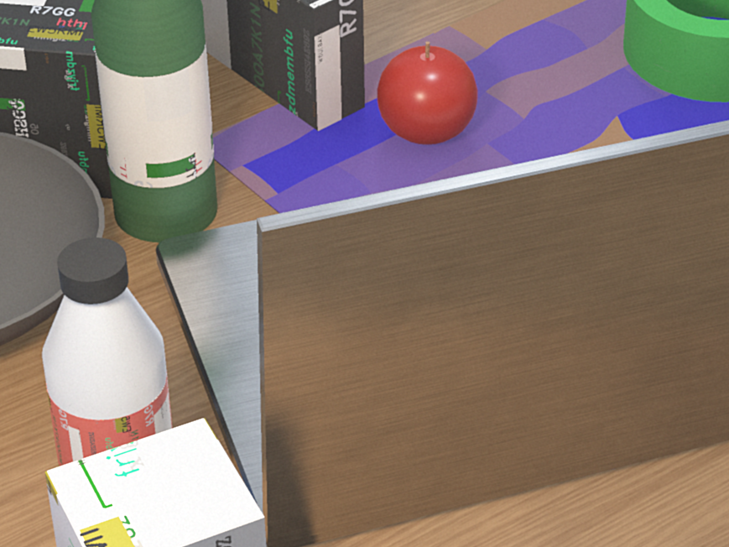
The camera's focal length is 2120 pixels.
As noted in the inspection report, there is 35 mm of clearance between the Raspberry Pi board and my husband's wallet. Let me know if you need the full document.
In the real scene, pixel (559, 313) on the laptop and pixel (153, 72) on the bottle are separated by 294 mm, point to point.
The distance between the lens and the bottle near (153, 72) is 1133 mm.
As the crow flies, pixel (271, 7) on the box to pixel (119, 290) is 381 mm.
